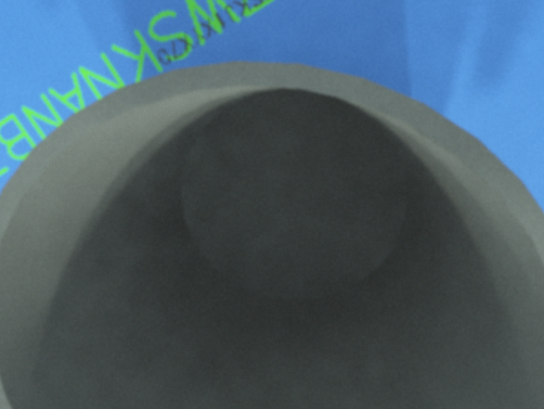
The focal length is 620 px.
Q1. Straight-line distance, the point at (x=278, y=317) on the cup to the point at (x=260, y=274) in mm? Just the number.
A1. 12

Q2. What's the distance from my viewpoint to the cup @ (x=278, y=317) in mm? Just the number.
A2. 163

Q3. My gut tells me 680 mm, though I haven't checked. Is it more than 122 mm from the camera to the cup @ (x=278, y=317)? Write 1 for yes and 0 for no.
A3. 1

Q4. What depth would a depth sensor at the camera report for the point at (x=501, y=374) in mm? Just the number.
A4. 105

